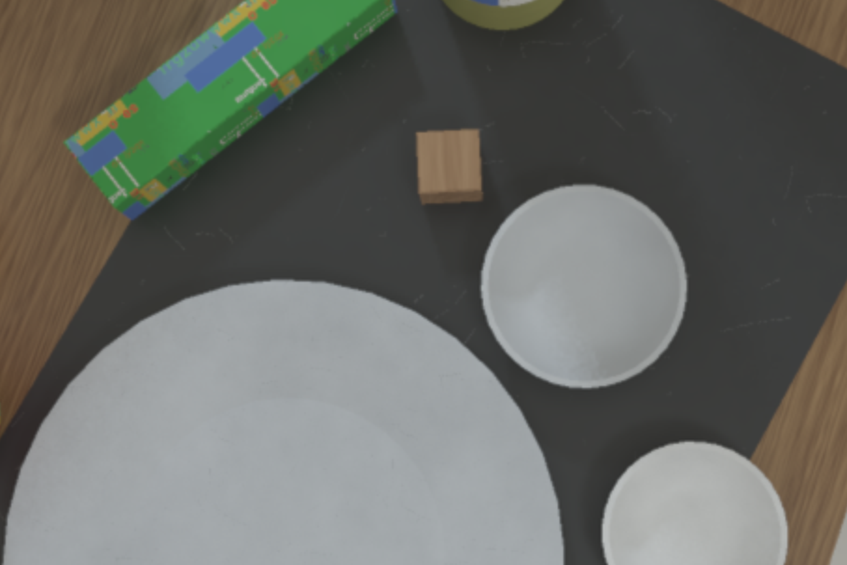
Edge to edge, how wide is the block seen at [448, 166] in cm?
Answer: ~3 centimeters.
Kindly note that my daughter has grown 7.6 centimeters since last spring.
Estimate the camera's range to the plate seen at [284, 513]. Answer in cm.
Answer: ~74.3 centimeters.
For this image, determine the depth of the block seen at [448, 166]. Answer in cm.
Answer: ~73.8 centimeters.
